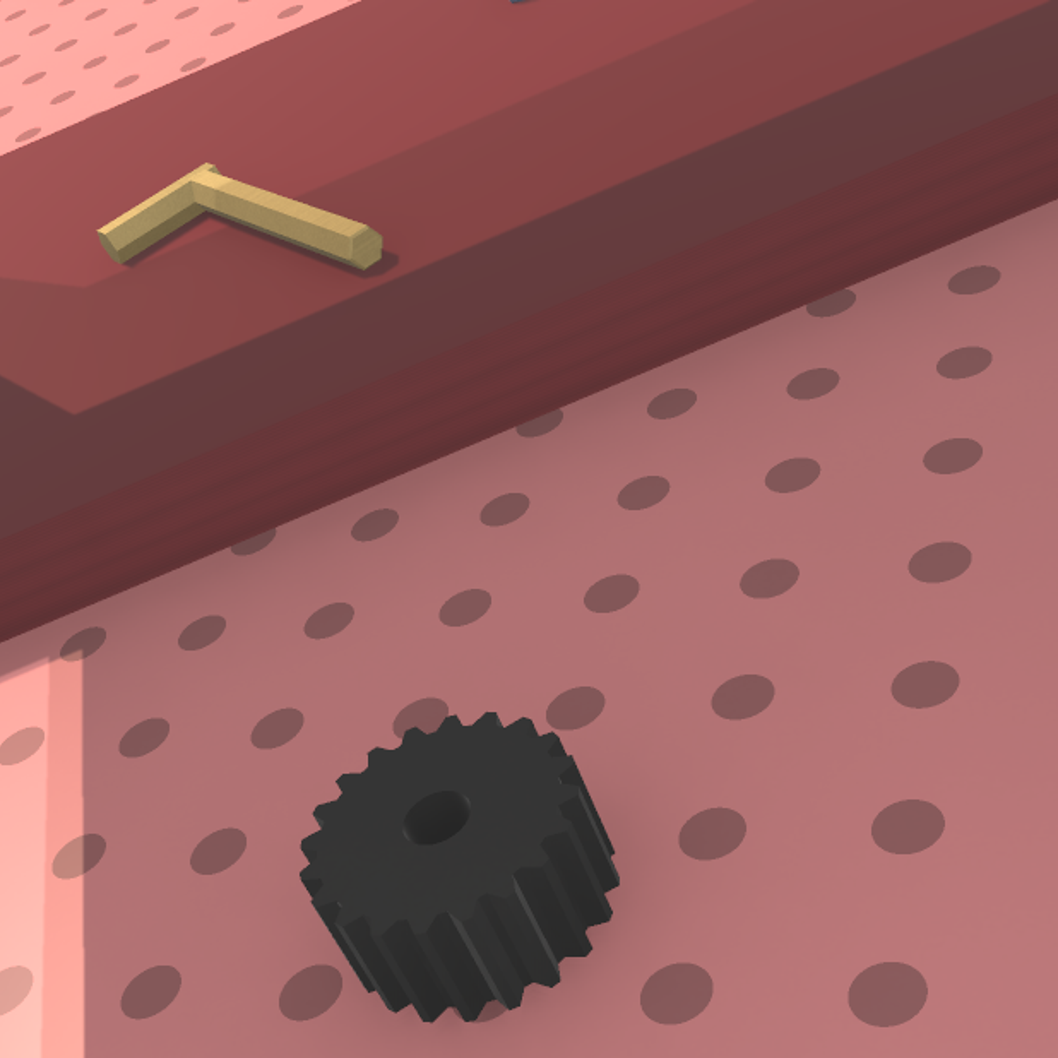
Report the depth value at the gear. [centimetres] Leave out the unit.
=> 18.4
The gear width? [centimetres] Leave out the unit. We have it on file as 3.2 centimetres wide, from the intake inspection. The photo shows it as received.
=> 3.2
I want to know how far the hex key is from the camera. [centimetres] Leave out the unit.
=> 33.1
